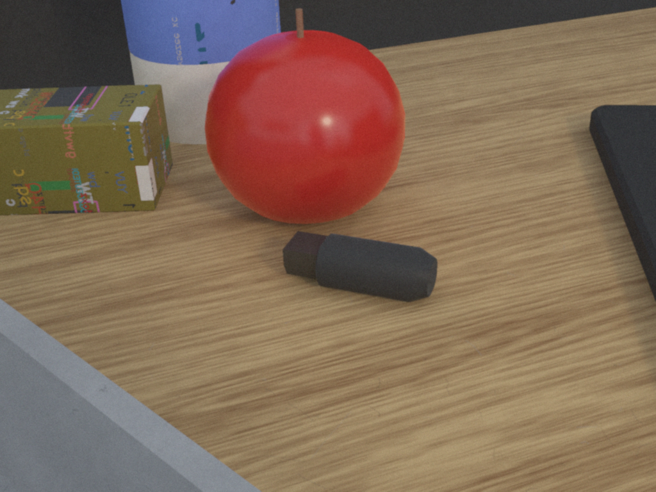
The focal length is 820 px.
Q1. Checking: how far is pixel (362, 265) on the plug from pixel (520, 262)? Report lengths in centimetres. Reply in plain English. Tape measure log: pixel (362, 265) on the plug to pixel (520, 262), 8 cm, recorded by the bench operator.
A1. Pixel (362, 265) on the plug and pixel (520, 262) are 8 cm apart.

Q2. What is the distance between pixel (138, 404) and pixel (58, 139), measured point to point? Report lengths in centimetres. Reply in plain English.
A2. Pixel (138, 404) and pixel (58, 139) are 26 cm apart.

